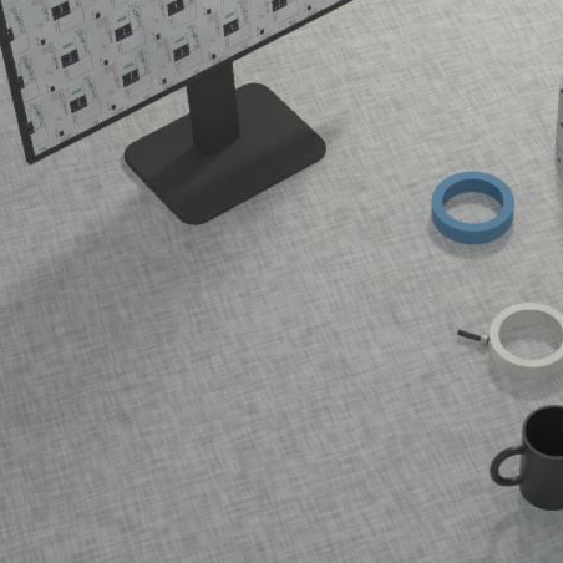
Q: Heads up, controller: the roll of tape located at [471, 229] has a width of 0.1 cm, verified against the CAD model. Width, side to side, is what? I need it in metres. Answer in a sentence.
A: It looks closer to 0.1 m, so I'd double-check that 0.1 cm.
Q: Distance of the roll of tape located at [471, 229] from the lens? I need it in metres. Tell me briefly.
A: Somewhere near 2.33 m.
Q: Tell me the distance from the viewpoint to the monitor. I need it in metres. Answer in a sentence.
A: It's 2.24 m away.
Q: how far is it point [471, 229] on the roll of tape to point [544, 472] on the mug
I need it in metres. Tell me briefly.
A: 0.4 m or so.
